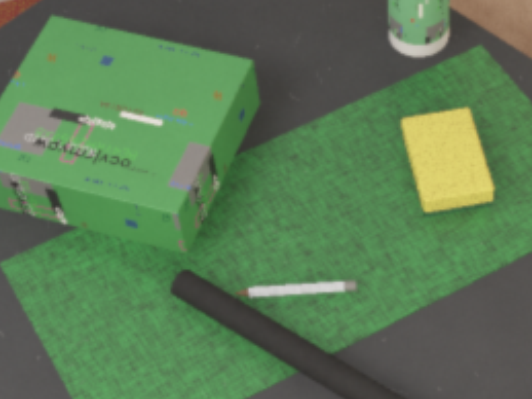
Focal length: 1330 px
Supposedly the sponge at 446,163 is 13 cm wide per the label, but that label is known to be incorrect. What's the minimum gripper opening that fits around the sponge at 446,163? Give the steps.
Distance ≈ 115.3 cm
Endpoints: (411, 171), (481, 153)
Span in pixels = √((481 − 411)² + (171 − 153)²) = 72 px
True span = distance × span in pixels / focal length = 115.3 × 72 / 1330 = 6.2 cm
